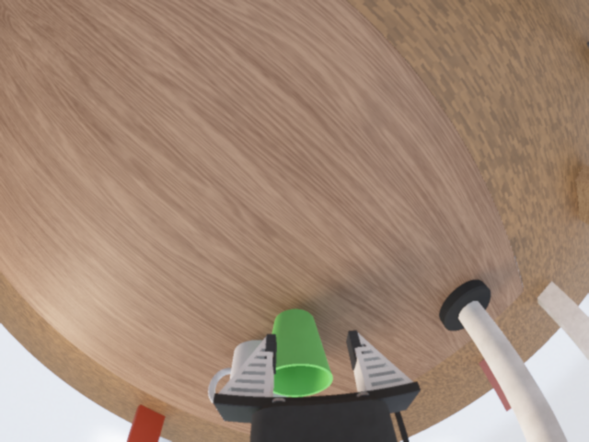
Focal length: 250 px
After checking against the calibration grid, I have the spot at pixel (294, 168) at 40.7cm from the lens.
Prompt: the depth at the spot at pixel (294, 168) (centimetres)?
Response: 40.7cm.

